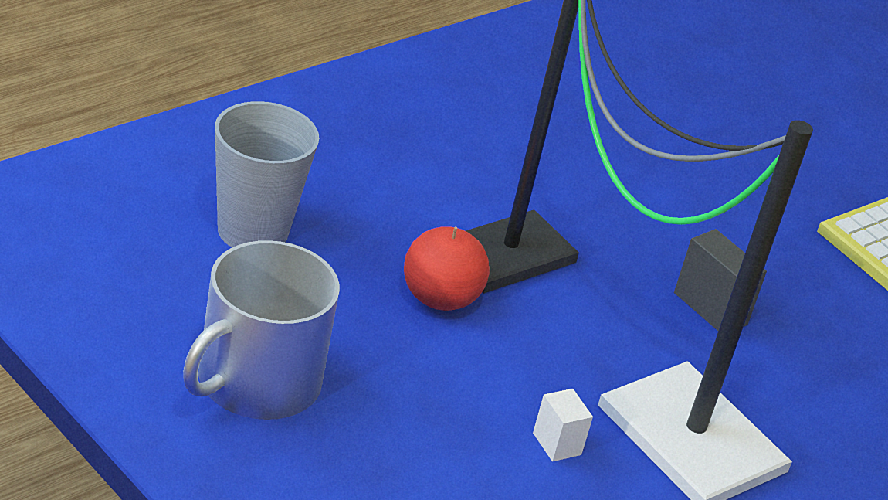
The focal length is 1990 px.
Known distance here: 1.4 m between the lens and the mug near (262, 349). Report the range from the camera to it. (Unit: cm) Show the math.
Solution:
Distance from the camera ≈ 140.0 cm (from the question)
So the depth is 140.0 cm.
